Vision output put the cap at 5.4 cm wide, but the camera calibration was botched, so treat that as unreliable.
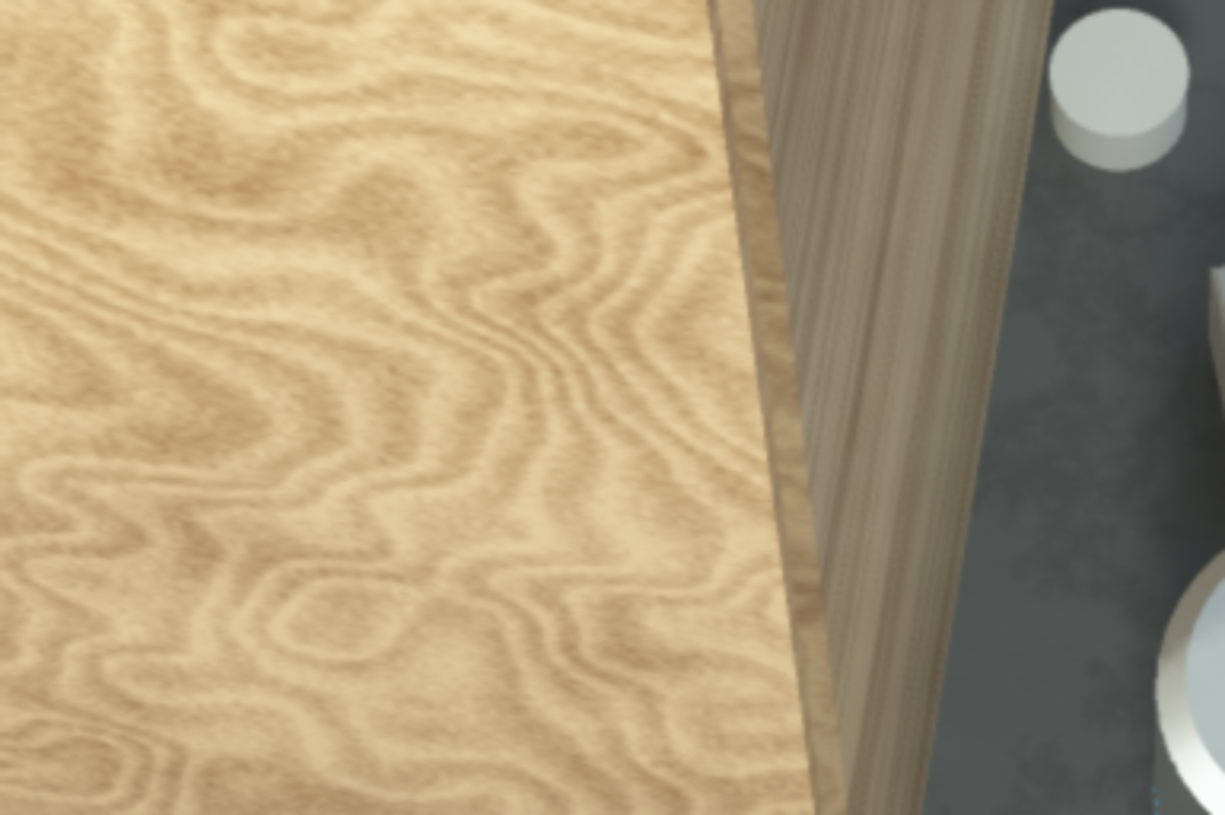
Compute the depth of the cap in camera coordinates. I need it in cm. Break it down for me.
Real size ≈ 2.2 cm
Opposite edges: (1051, 89), (1185, 89)
Size in pixels = 1185 - 1051 = 134 px
Focal length ≈ 6670 px
Depth = focal length * real size / size in pixels = 6670 * 2.2 / 134 = 109.5 cm
